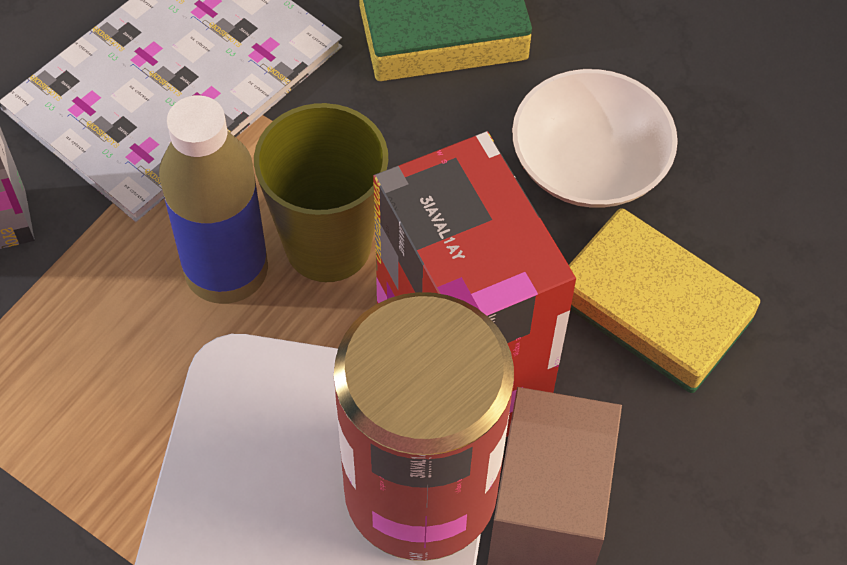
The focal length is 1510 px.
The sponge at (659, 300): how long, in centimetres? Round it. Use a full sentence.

The overall length of the sponge at (659, 300) works out to 10 centimetres.

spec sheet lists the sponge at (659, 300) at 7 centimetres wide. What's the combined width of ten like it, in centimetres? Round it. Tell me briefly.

That would be 70 centimetres.

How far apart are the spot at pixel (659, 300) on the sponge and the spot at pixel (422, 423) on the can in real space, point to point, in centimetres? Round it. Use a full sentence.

The direct distance between the spot at pixel (659, 300) on the sponge and the spot at pixel (422, 423) on the can works out to 38 centimetres.

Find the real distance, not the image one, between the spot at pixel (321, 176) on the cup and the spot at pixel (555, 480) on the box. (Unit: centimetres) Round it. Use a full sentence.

The vector from the spot at pixel (321, 176) on the cup to the spot at pixel (555, 480) on the box has a length of 25 centimetres.

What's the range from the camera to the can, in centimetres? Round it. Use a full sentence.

The distance between the lens and the can is 54 centimetres.

